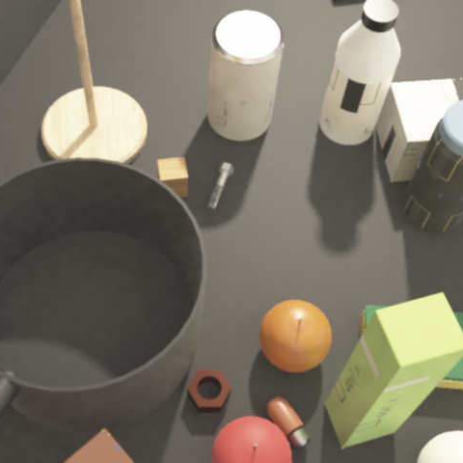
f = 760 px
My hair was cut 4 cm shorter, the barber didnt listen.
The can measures 6.3 cm across.
